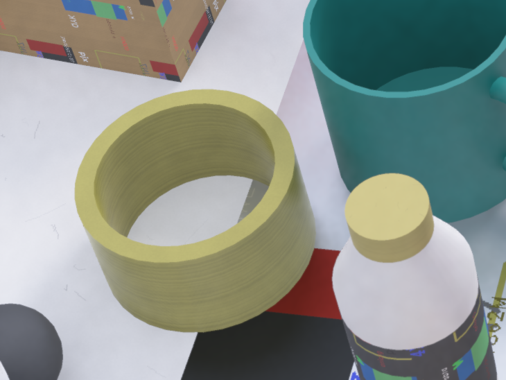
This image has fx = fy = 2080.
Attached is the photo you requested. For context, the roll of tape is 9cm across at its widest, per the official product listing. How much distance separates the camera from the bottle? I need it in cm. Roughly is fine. 74cm
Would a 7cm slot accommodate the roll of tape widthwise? no
